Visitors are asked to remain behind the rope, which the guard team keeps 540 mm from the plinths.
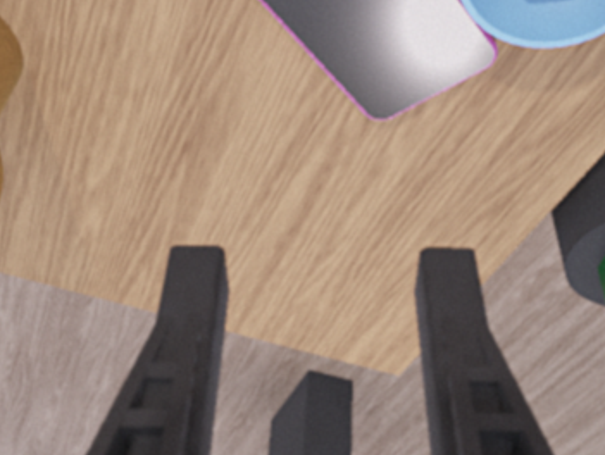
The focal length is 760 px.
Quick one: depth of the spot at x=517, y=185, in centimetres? 42.2
